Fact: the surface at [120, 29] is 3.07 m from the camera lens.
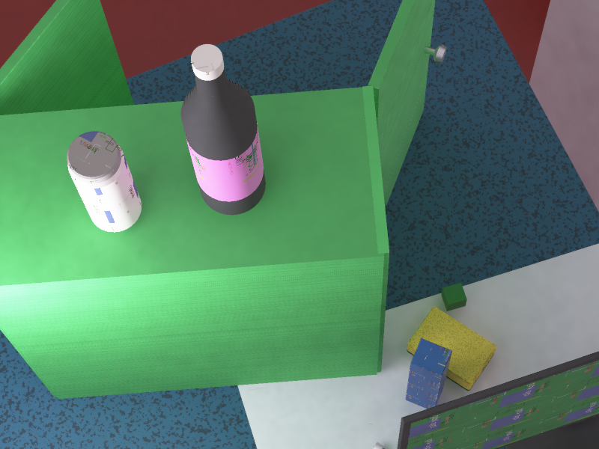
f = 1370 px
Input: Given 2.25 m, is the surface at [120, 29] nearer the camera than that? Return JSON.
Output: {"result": false}
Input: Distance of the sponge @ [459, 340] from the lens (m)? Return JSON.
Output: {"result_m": 1.97}
